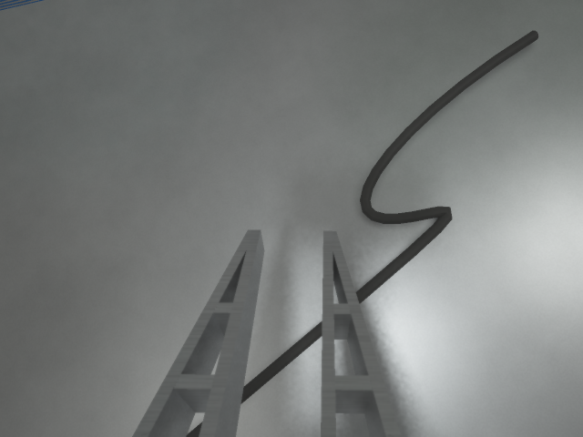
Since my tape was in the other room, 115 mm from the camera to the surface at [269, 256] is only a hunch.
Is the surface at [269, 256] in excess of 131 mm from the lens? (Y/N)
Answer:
Y
